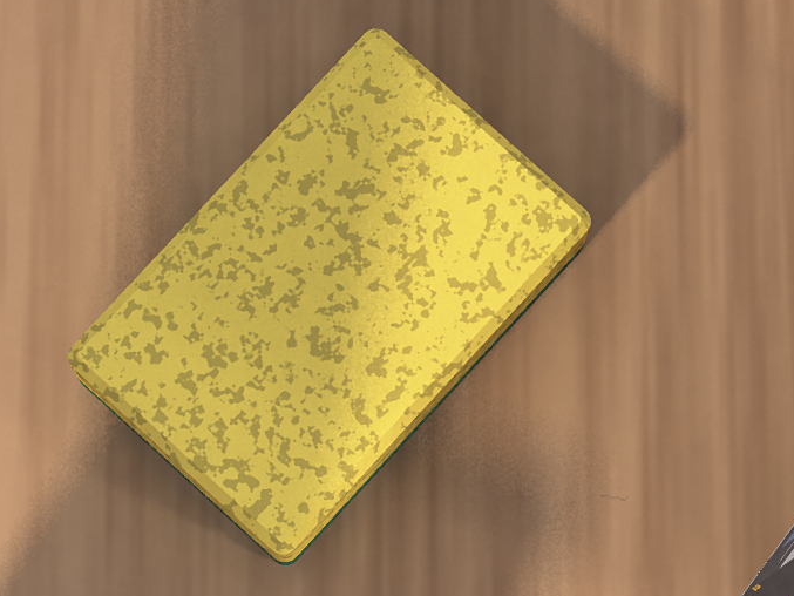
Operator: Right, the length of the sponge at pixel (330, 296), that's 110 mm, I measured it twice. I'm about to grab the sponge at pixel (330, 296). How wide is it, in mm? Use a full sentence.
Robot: In reality, the sponge at pixel (330, 296) is 73 mm wide.
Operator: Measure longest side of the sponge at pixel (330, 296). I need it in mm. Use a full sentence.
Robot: The overall length of the sponge at pixel (330, 296) works out to 110 mm.
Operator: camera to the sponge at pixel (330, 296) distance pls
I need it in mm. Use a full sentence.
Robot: The distance between the lens and the sponge at pixel (330, 296) is 784 mm.
